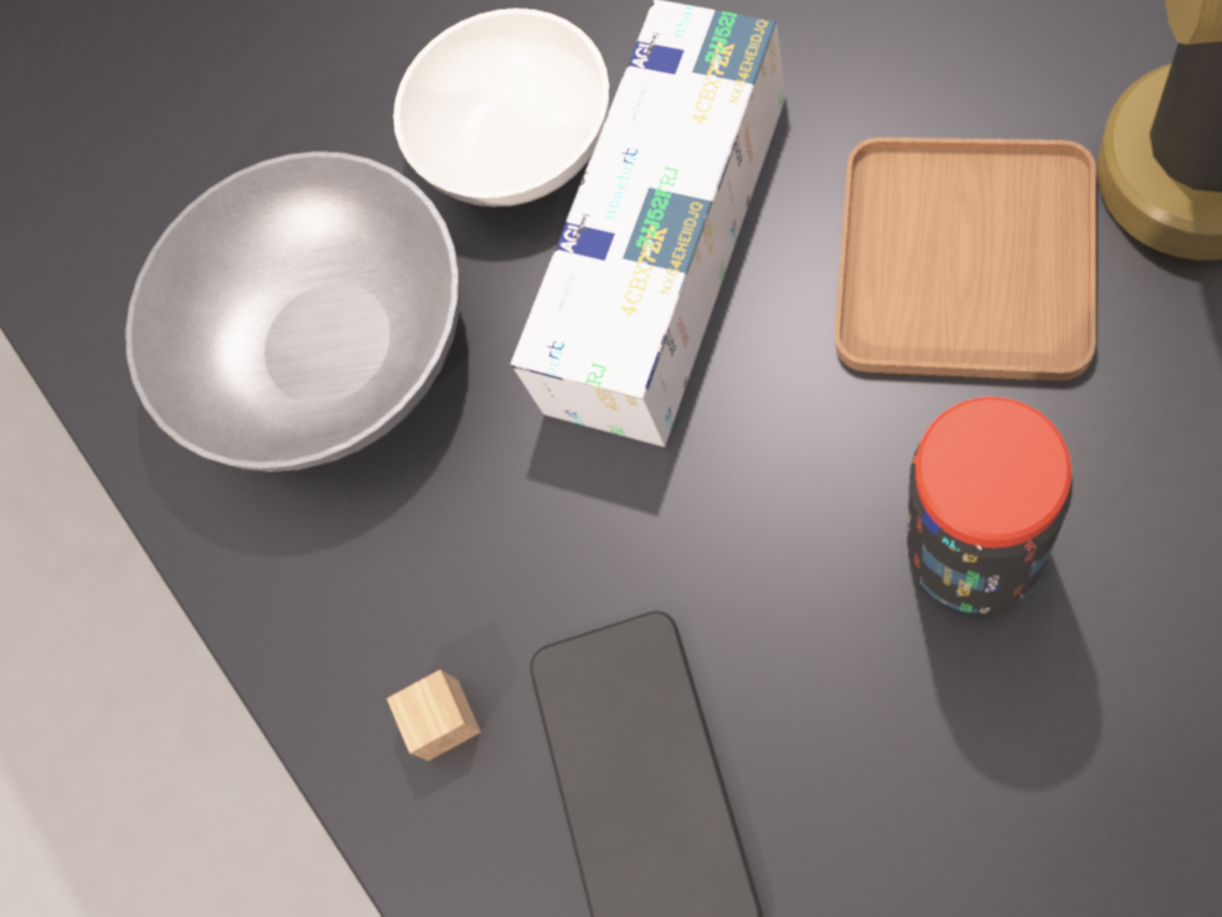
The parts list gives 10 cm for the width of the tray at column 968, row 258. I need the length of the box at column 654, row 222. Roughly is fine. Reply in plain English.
It's 18 cm long.
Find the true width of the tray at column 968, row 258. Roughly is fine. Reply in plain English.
10 cm
